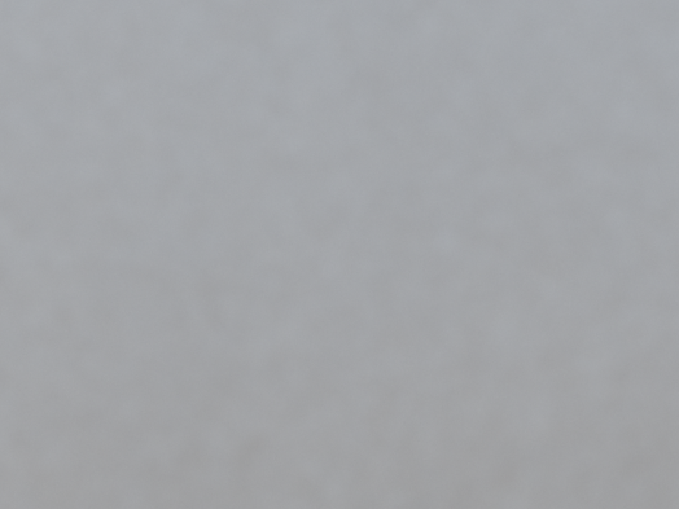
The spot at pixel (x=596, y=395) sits 61.2 centimetres from the camera.
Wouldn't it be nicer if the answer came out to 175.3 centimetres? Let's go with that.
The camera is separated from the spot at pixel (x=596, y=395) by 61.2 centimetres.
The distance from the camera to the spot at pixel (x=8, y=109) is 57.4 centimetres.
